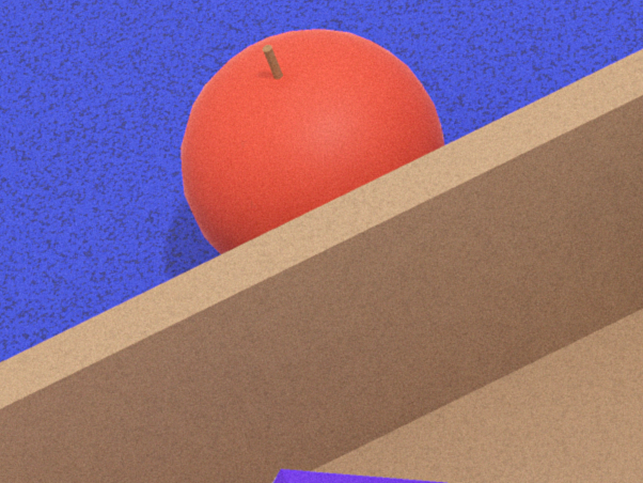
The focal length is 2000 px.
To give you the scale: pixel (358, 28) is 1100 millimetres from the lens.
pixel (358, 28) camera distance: 1100 millimetres
